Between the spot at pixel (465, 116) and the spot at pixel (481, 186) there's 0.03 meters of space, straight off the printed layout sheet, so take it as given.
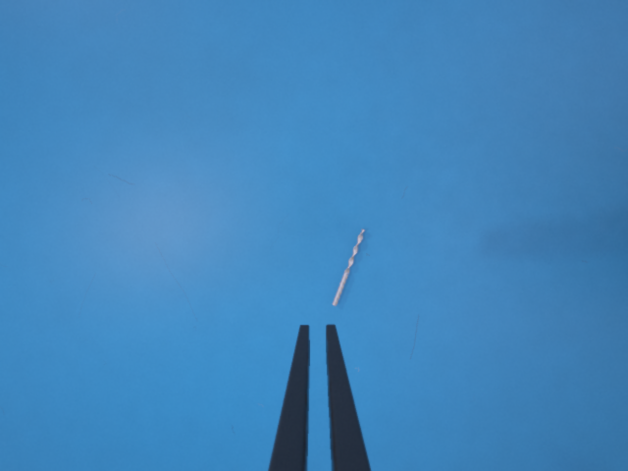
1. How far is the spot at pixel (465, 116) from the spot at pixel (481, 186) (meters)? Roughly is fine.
0.03
